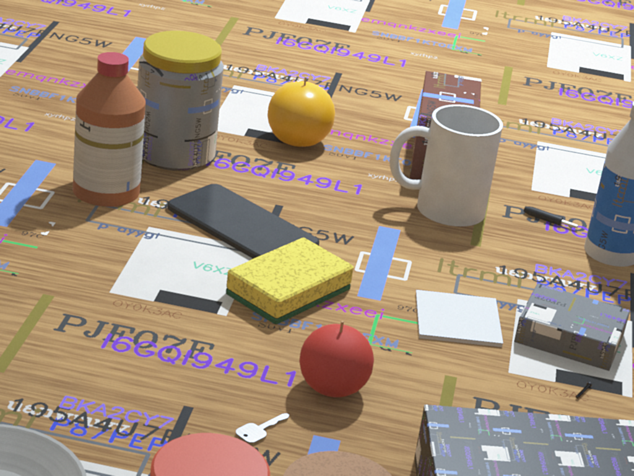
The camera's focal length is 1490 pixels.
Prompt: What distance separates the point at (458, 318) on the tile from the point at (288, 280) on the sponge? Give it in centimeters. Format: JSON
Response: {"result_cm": 16}

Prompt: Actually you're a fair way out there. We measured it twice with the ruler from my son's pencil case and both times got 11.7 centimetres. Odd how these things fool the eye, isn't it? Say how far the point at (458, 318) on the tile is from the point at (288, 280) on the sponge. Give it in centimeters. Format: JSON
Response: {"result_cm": 11.7}

